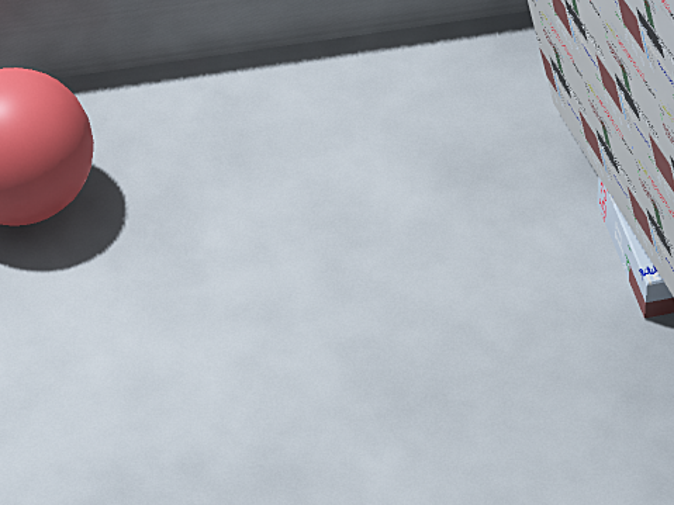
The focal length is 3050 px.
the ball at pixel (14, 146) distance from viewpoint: 4.1 ft
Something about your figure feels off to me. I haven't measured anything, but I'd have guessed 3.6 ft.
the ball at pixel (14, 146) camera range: 4.1 ft
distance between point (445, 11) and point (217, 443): 0.9 ft
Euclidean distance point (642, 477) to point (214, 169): 0.8 ft
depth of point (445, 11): 4.5 ft
